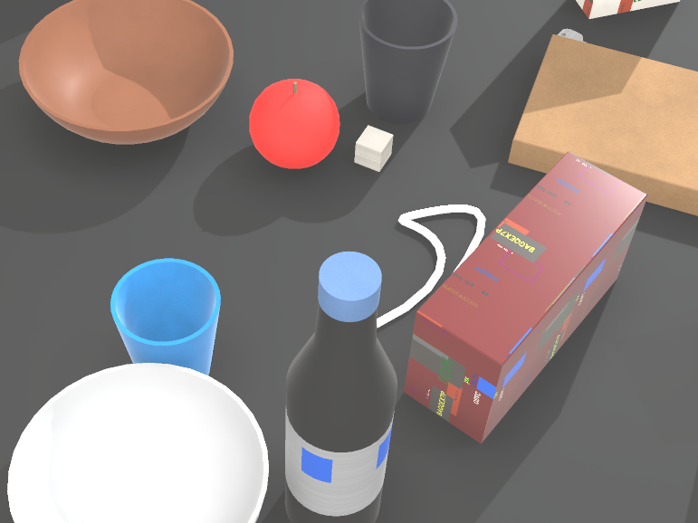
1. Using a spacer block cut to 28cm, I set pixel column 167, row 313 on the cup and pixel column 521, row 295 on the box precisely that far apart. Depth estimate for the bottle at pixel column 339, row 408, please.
71.2cm
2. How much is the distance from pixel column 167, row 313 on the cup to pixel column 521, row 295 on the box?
28cm
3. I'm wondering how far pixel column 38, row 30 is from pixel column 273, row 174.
26.2cm
